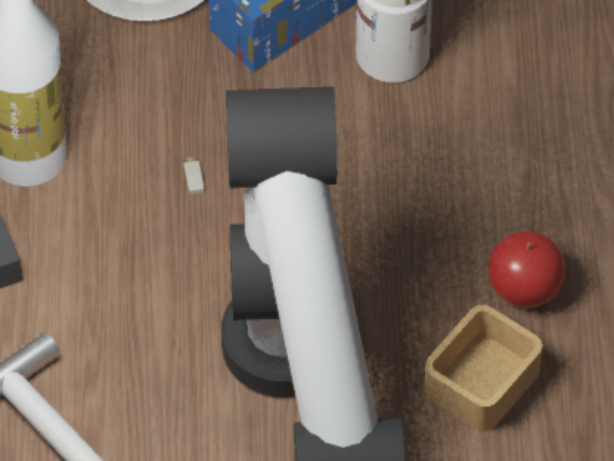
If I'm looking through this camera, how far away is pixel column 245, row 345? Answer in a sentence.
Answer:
It's 3.95 m away.
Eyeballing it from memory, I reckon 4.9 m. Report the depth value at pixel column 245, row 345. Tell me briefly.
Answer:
3.95 m from the camera.
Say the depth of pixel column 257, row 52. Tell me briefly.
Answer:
Estimated at 4.15 m.
